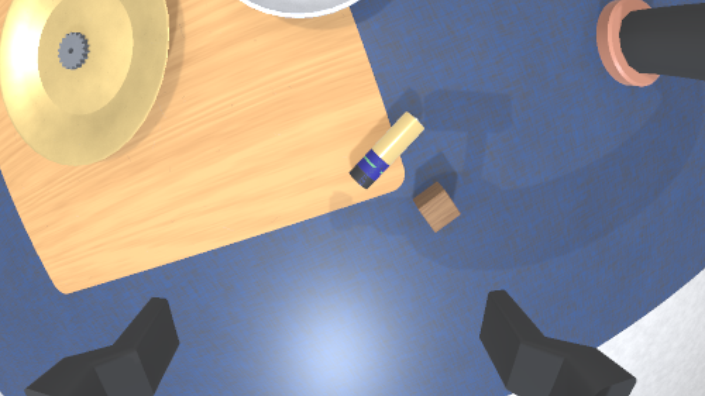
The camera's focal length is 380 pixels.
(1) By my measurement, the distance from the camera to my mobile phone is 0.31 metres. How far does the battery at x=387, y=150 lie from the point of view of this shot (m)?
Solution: 0.299 metres
